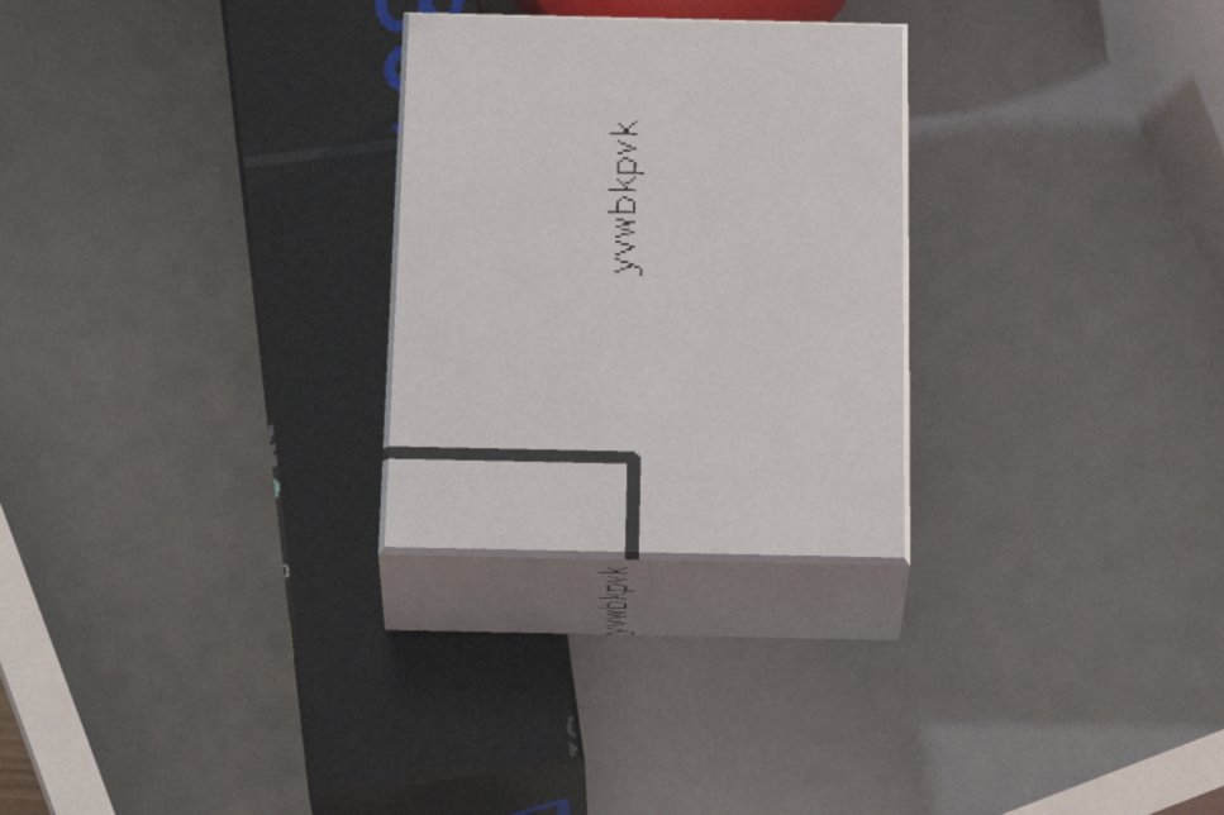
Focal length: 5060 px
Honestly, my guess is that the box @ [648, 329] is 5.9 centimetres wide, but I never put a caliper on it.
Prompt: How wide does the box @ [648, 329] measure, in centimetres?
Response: 7.1

